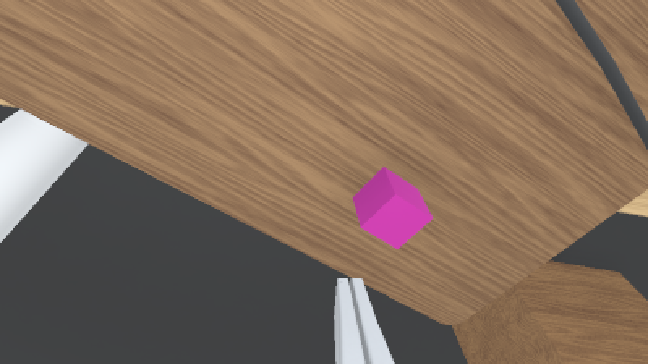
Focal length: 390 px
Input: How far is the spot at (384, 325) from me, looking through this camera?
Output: Somewhere near 60.6 inches.
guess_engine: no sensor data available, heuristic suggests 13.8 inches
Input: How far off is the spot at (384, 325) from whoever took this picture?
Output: It's roughly 60.6 inches from the lens.
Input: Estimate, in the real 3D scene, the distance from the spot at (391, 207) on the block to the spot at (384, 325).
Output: Somewhere around 56.5 inches.
